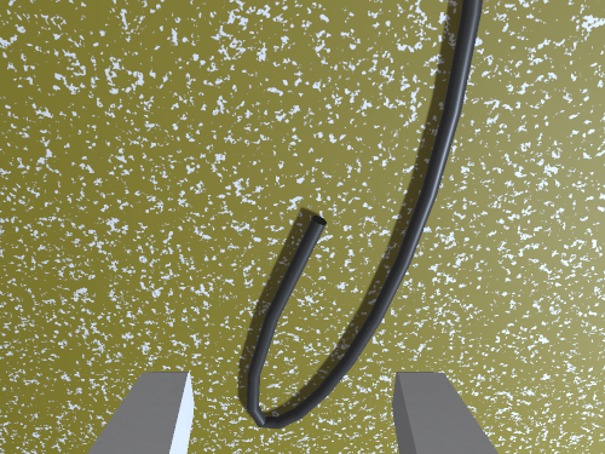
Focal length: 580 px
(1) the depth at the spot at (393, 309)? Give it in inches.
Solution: 8.4 inches from the camera.
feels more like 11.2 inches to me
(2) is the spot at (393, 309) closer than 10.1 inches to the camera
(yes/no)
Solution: Yes.
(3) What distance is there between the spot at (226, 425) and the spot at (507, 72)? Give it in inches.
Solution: roughly 7 inches
